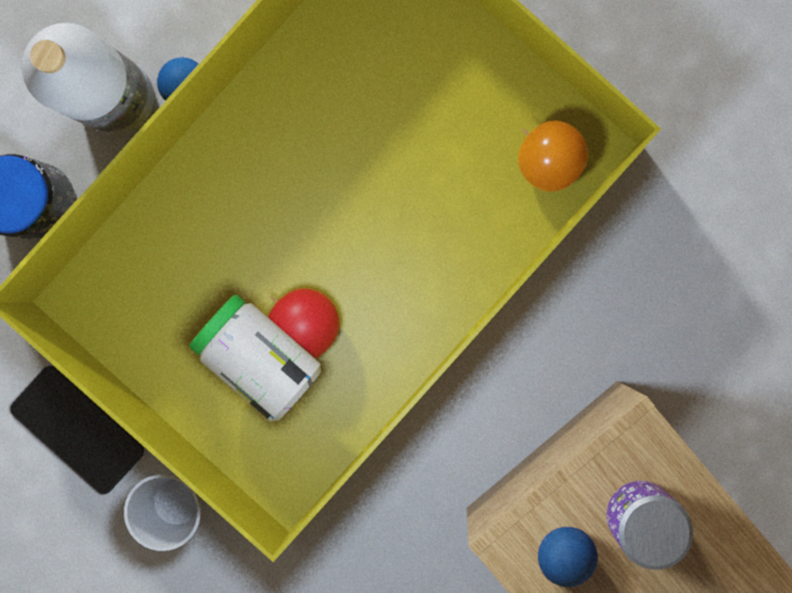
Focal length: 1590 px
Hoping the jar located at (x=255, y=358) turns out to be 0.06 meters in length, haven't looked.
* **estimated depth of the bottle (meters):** 1.56
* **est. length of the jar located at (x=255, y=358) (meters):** 0.12
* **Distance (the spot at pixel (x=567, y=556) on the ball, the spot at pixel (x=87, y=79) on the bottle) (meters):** 0.65
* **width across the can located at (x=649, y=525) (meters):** 0.06
